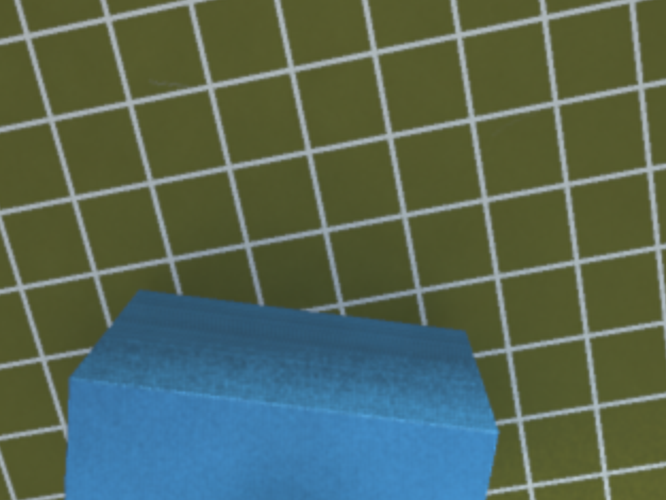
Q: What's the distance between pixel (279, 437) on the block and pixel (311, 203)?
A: 0.059m
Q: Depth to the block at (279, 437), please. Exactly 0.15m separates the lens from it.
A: 0.15m
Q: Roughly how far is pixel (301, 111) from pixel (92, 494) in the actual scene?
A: 0.087m
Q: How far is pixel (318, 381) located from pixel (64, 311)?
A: 0.071m
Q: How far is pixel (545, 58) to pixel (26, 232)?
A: 0.119m
